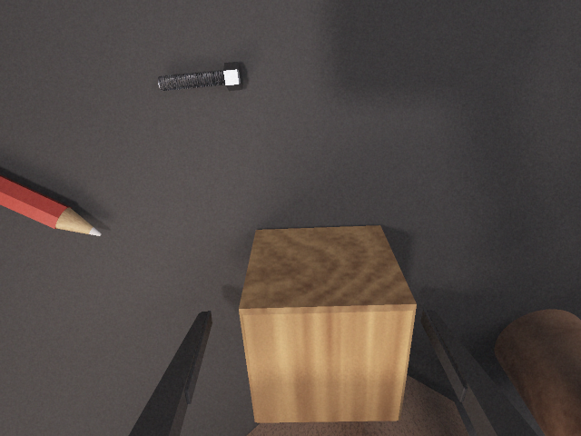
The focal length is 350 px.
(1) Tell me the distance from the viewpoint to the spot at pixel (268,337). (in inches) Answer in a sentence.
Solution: I'd estimate 3.4 in.
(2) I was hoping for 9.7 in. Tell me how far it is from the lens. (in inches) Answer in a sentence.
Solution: I'd estimate 3.4 in.
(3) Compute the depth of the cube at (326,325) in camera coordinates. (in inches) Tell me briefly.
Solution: Maybe 3.3 in.
